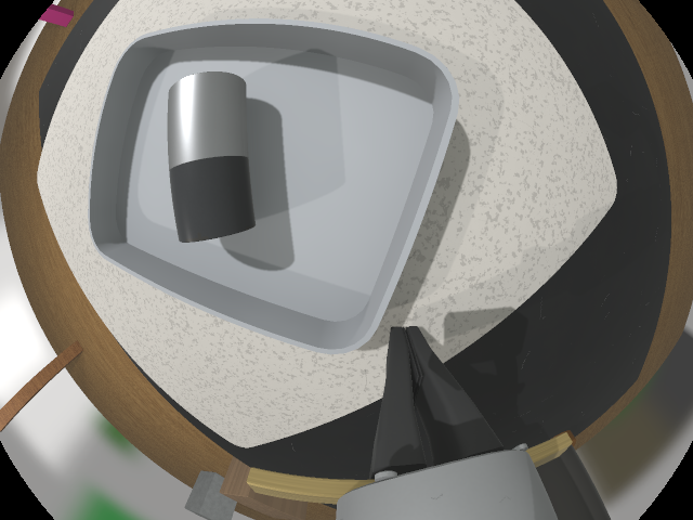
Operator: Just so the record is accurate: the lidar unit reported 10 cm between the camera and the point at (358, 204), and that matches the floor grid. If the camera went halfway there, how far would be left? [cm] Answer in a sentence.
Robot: It works out to 5 cm.
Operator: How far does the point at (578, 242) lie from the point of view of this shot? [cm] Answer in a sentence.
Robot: The range from the camera to the point at (578, 242) is 10.1 cm.
